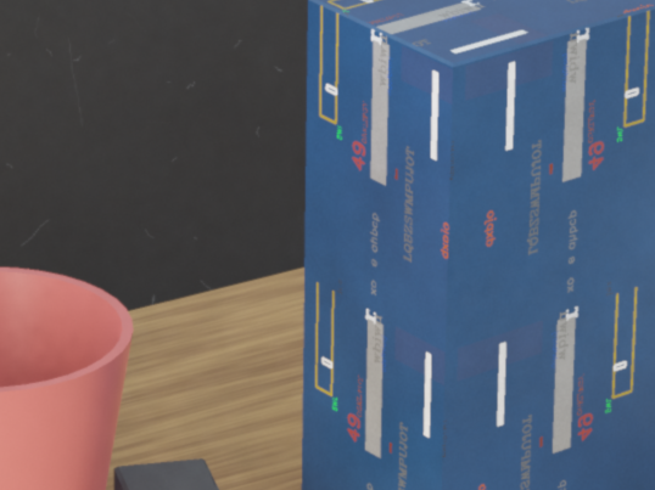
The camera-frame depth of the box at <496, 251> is 1.37 meters.
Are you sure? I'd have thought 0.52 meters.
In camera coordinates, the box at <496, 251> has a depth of 1.37 meters.
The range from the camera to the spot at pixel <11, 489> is 1.35 meters.
